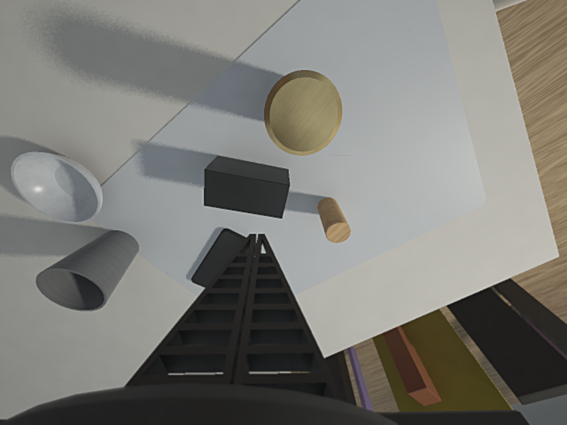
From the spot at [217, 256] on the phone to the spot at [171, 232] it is 8.3 centimetres.
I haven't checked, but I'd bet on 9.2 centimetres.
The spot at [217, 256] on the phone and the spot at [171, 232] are 8.3 centimetres apart.
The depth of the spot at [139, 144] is 27.9 centimetres.
